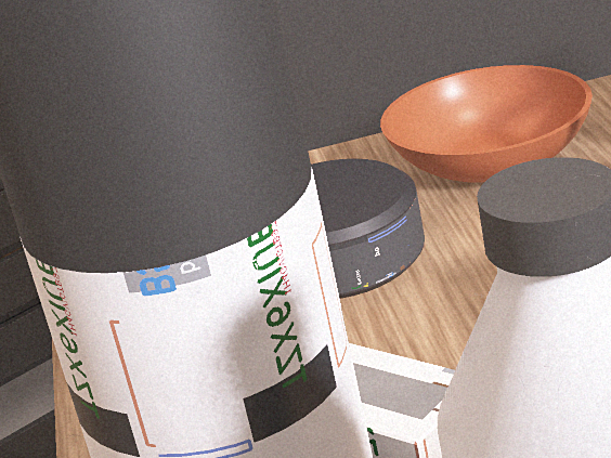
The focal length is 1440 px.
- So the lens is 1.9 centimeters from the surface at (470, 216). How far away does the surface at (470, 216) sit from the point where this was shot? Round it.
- 1.9 centimeters can't be right. It looks like about 71 centimeters.
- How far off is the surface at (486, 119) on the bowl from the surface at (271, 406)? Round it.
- approx 41 centimeters
